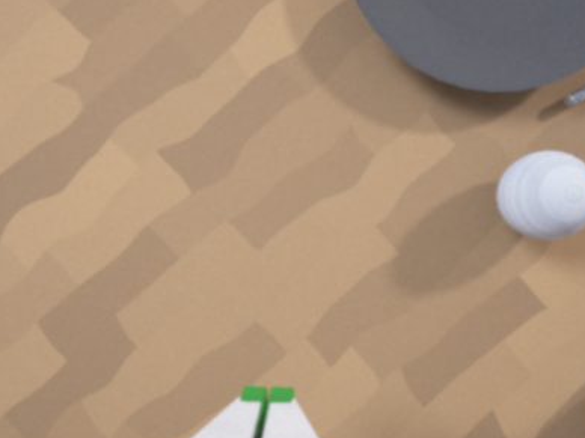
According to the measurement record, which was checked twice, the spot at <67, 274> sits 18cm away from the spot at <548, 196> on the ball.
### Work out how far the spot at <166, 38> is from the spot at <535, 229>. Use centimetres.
15.7cm

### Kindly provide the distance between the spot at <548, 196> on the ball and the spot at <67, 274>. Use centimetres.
18cm

